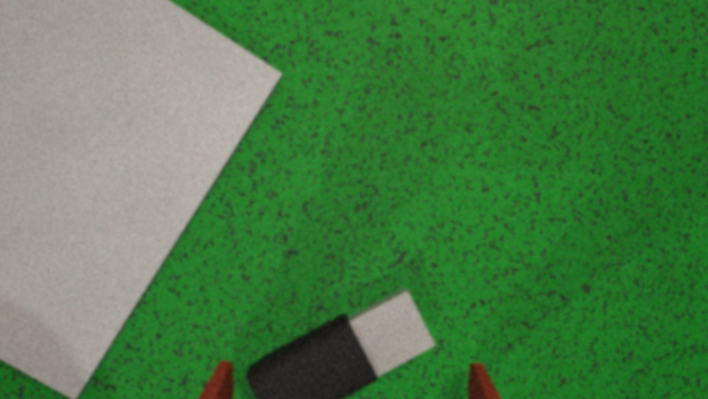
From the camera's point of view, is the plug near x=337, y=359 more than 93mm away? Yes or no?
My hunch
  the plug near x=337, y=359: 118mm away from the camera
Yes.
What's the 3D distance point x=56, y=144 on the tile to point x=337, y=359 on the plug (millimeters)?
87mm.
